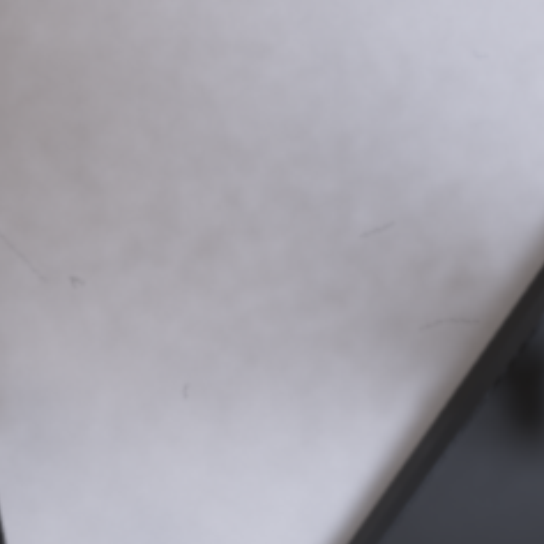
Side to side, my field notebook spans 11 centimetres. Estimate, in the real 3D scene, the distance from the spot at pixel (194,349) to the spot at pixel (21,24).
Straight line: 4.9 centimetres.
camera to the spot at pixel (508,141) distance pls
11.3 centimetres from the camera.
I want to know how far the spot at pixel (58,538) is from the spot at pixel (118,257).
Close to 5.1 centimetres.
